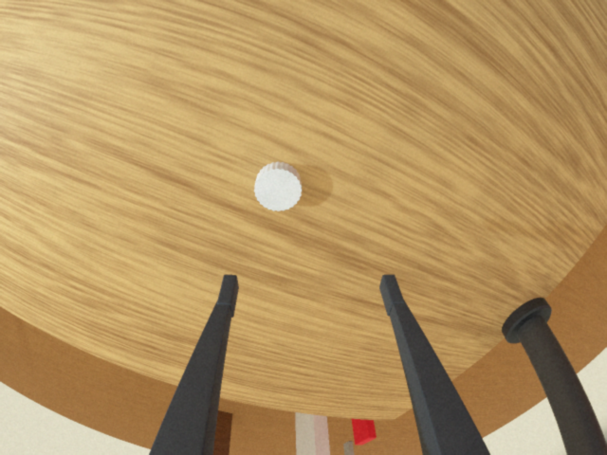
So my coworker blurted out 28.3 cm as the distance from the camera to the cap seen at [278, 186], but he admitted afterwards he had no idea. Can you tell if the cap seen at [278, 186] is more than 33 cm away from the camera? no
